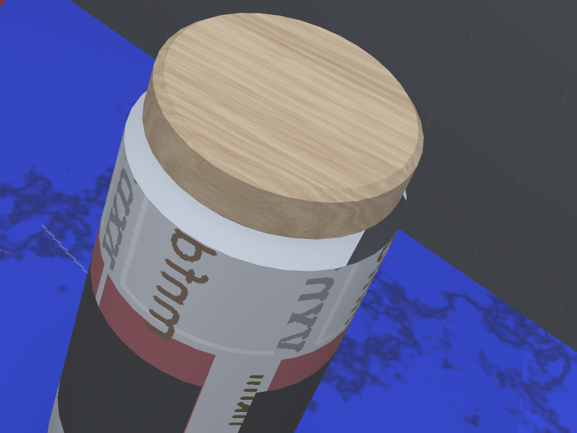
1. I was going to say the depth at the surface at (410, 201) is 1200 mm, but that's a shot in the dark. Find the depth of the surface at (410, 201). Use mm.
approx. 728 mm
